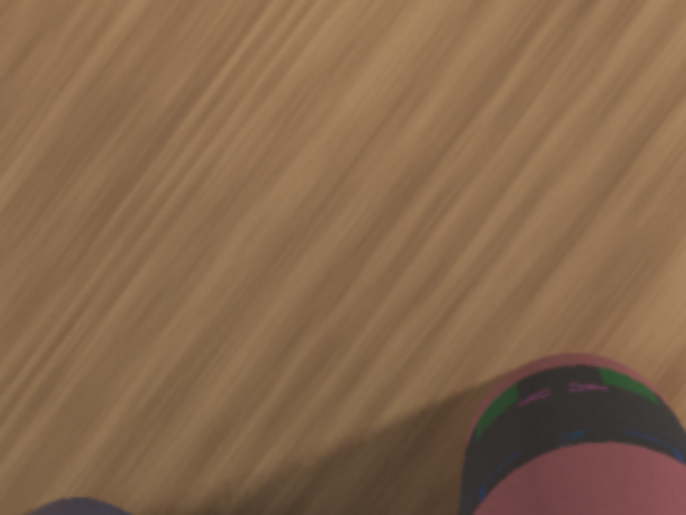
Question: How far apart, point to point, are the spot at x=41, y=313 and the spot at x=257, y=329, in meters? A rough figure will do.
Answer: 0.05 m

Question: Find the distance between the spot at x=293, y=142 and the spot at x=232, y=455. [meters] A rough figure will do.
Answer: 0.07 m

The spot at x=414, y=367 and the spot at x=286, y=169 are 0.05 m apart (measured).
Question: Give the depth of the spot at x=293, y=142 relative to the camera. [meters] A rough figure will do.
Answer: 0.3 m

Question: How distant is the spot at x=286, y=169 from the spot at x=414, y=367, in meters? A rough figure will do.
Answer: 0.05 m

